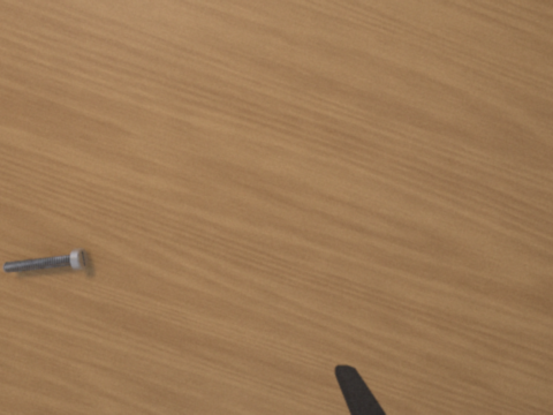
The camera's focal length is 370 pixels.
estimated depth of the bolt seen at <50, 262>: 19 centimeters
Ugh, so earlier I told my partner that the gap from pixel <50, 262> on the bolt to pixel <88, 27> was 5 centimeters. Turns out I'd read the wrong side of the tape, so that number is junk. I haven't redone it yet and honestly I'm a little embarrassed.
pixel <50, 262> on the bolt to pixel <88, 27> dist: 12 centimeters
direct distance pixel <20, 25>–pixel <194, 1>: 9 centimeters
